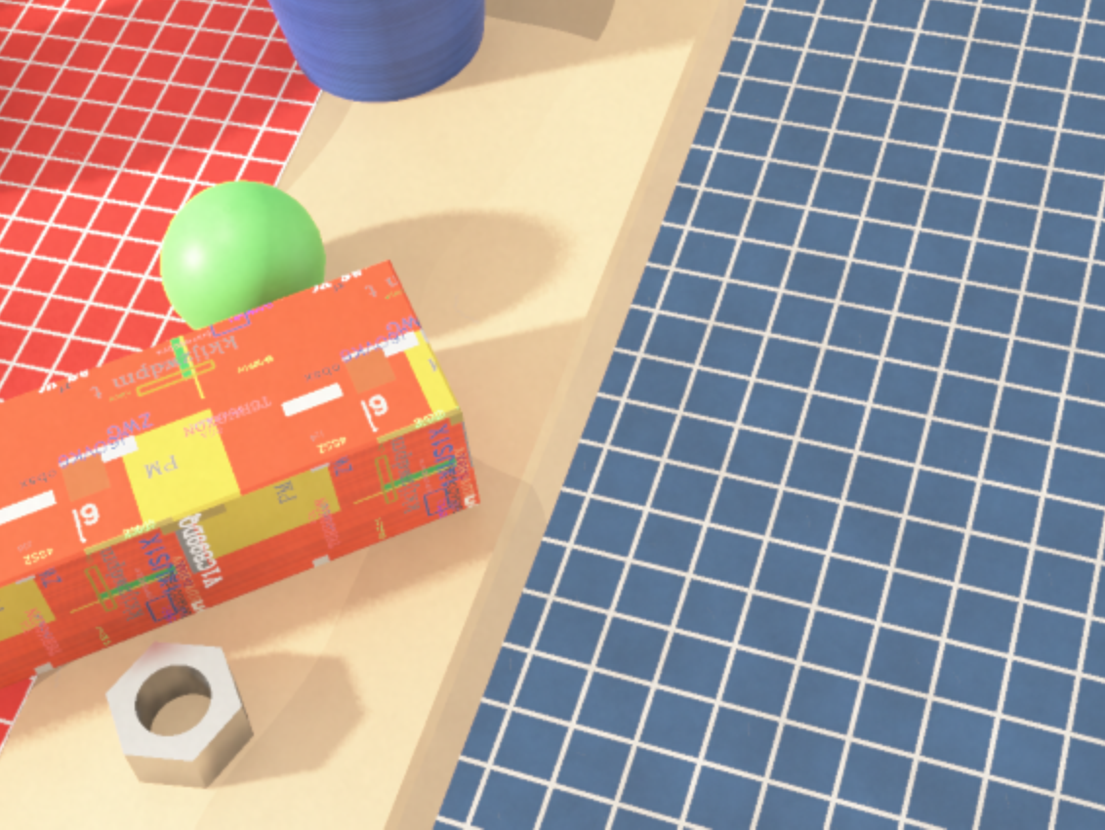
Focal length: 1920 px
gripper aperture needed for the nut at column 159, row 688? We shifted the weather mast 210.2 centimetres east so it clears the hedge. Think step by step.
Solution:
Depth ≈ 39.5 cm
Edges: (119, 736), (239, 694)
Span in pixels = √((239 − 119)² + (736 − 694)²) = 127 px
True span = depth × span in pixels ÷ focal length = 39.5 × 127 ÷ 1920 = 2.6 cm
